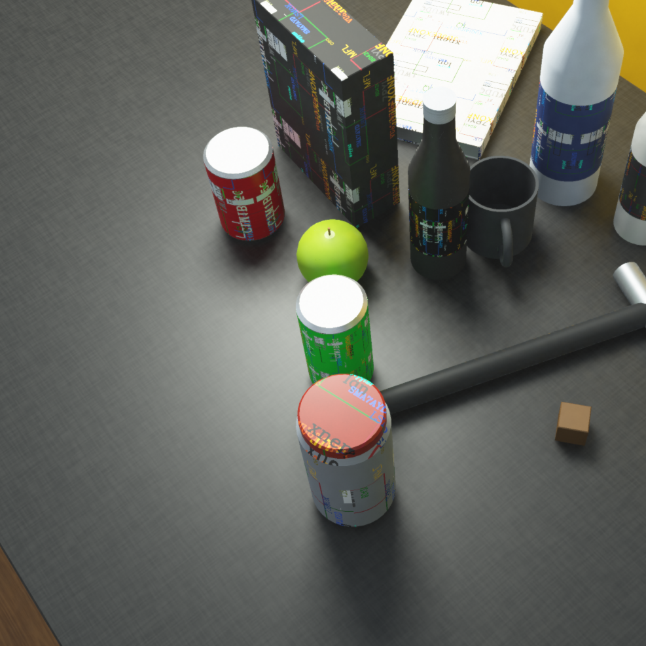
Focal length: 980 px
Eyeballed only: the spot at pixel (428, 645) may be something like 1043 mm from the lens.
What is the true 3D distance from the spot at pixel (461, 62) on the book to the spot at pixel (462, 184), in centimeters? 32.4 cm
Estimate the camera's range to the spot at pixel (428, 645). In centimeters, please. 83.1 cm
